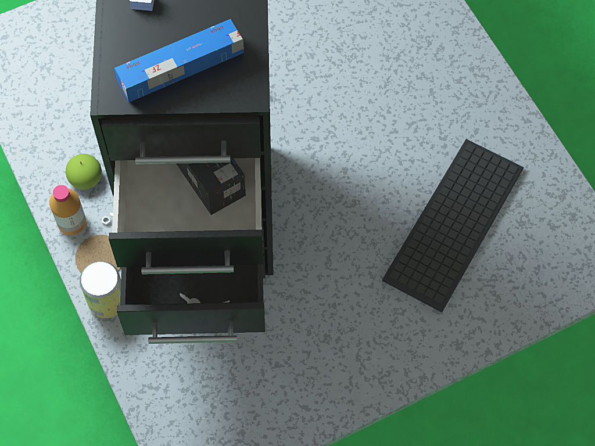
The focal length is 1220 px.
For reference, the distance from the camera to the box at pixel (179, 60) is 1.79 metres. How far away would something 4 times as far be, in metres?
7.16
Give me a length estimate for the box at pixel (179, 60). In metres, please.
0.19
